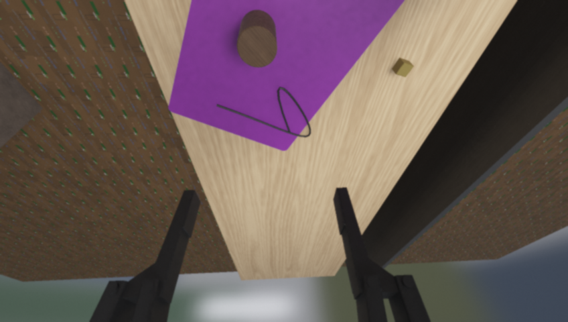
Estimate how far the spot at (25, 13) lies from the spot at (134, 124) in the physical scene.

72.3 cm

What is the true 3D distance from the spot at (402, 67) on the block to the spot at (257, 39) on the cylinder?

27.1 cm

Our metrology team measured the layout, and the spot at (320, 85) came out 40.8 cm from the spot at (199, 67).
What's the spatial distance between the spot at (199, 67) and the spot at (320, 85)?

40.8 cm

